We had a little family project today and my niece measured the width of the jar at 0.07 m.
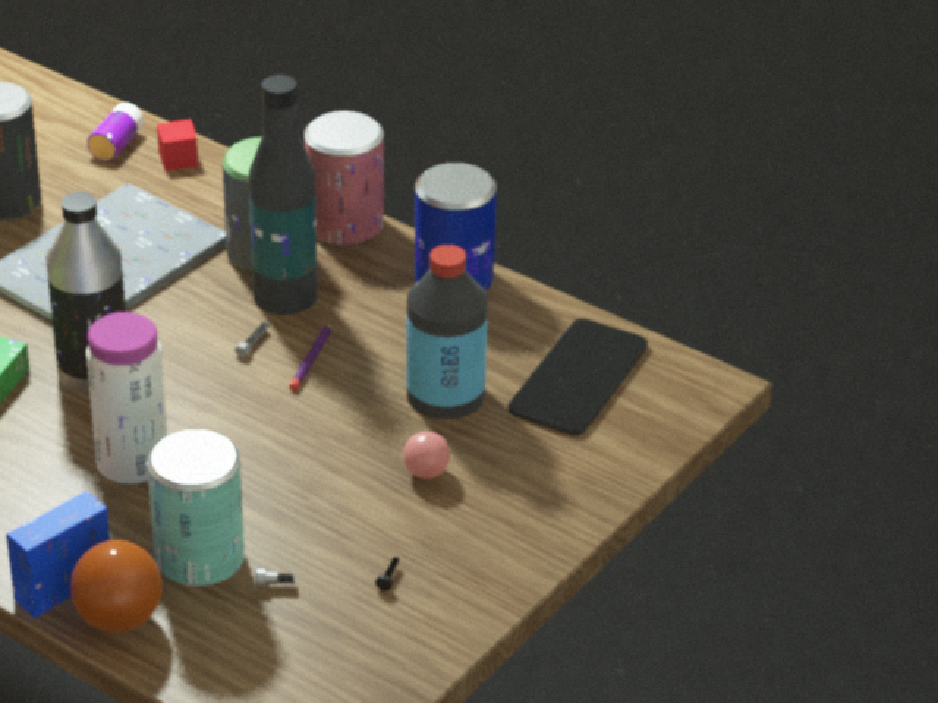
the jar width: 0.07 m
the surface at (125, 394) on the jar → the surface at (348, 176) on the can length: 0.47 m
